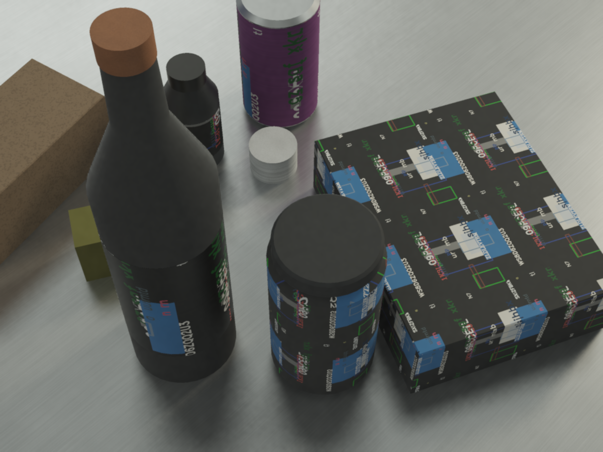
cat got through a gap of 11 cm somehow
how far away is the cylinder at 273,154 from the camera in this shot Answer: roughly 75.1 cm
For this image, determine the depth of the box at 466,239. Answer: roughly 66.3 cm
